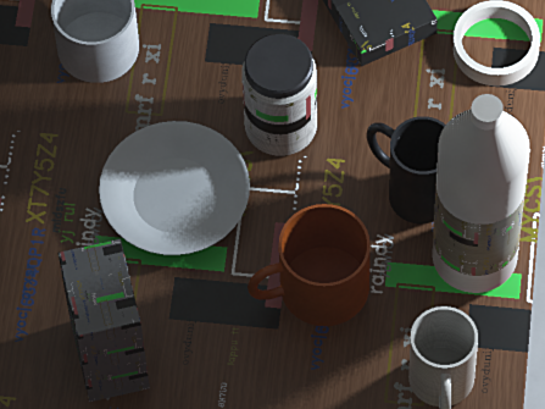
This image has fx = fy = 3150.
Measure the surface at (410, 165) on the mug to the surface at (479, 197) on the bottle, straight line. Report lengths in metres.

Roughly 0.25 m

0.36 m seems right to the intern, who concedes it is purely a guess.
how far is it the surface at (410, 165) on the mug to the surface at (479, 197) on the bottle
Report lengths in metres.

Roughly 0.25 m

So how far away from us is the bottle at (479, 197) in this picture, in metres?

Roughly 3.05 m

